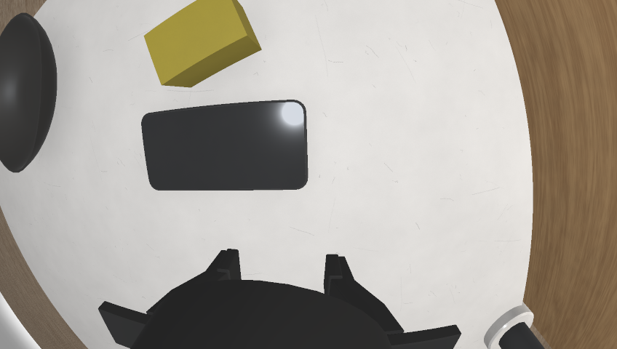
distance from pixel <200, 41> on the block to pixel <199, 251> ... 197 mm
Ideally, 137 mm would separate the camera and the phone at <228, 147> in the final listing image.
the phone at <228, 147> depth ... 207 mm
